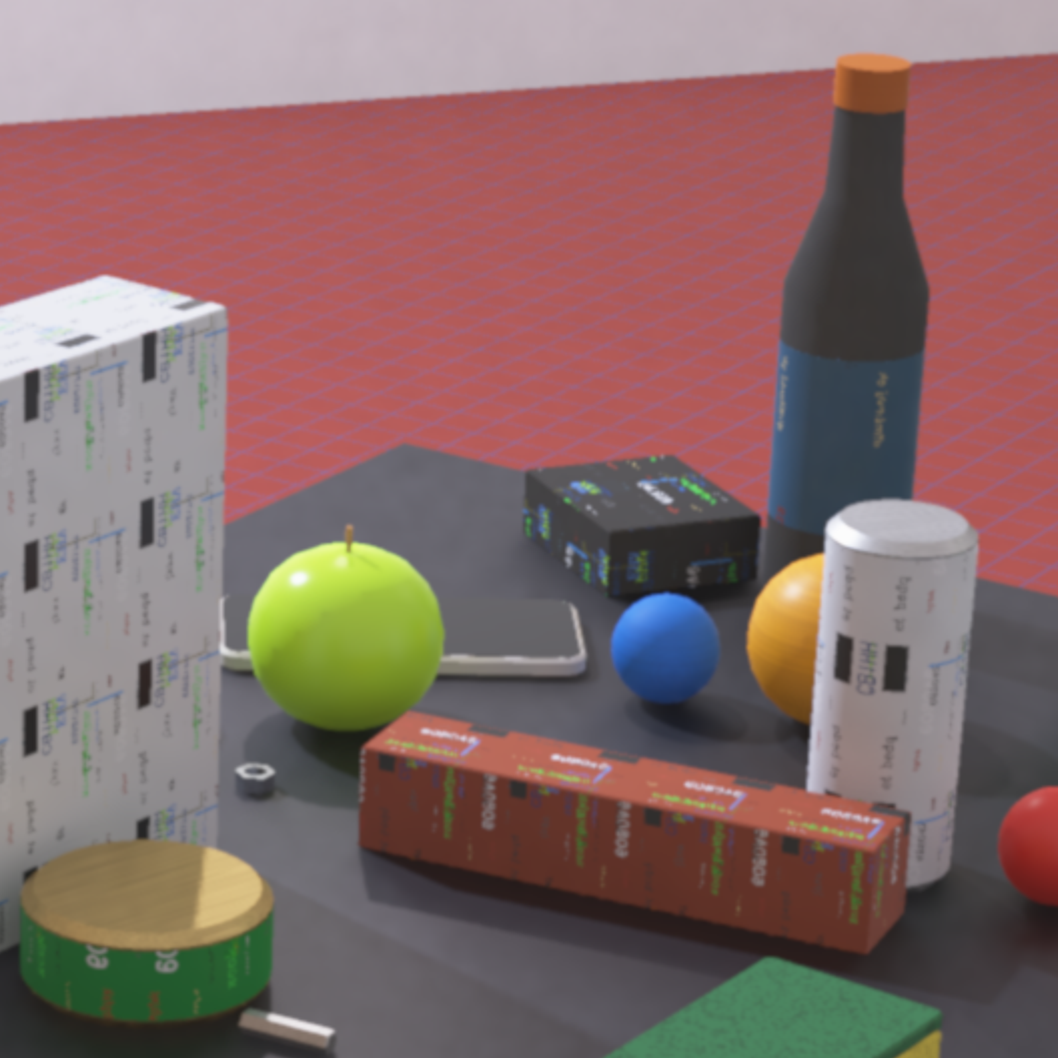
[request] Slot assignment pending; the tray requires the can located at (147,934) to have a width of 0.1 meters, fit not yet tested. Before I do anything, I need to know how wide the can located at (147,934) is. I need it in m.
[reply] 0.08
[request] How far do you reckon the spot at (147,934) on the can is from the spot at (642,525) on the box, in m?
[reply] 0.48
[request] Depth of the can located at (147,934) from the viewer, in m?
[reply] 1.47
